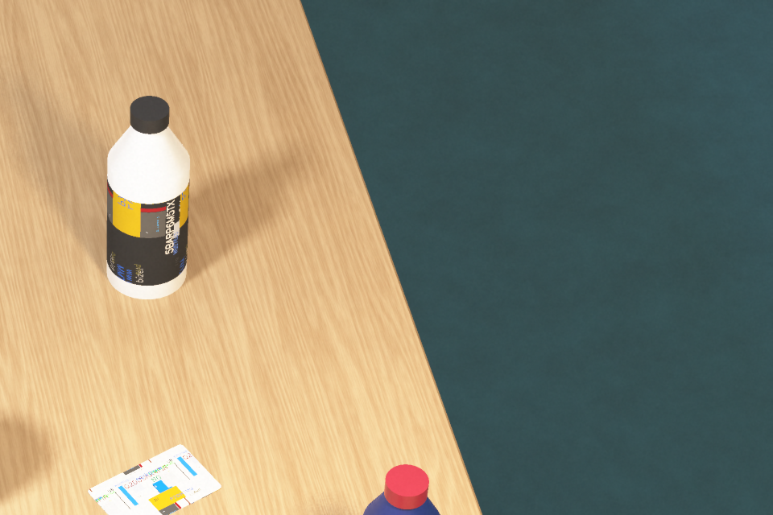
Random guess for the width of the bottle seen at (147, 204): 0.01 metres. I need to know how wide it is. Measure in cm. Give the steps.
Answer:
Depth: about 223.5 cm
Opposite edges: (107, 197), (188, 197)
Apparent span = 188 - 107 = 81 px
Focal length: about 2880 px
Real span = depth * apparent span / focal length = 223.5 * 81 / 2880 = 6.3 cm
